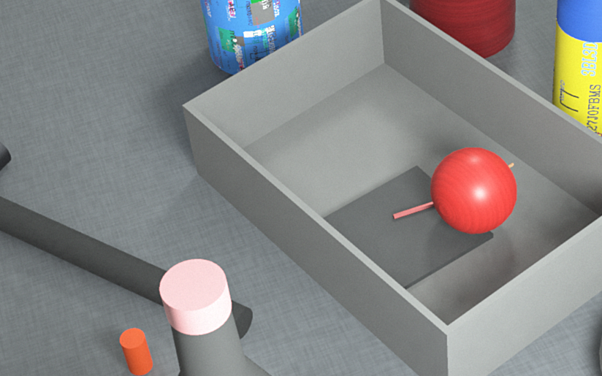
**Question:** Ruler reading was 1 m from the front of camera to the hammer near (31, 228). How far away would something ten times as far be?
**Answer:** It works out to 10 m.

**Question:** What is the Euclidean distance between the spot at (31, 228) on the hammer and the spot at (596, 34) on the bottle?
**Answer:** I get 0.444 m.

